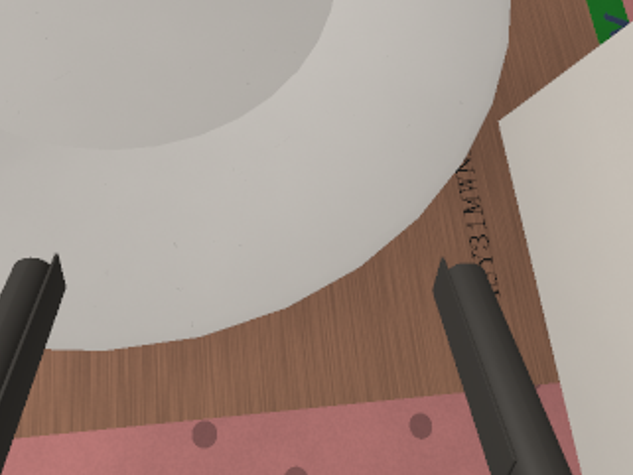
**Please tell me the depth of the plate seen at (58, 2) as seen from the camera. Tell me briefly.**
Approximately 154 millimeters.

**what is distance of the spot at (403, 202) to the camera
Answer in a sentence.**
The depth is 155 millimeters.

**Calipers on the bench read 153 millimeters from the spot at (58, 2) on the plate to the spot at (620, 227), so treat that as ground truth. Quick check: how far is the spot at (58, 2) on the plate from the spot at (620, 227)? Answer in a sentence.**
You said it's 153 millimeters.

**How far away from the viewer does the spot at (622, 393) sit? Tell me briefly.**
150 millimeters from the camera.

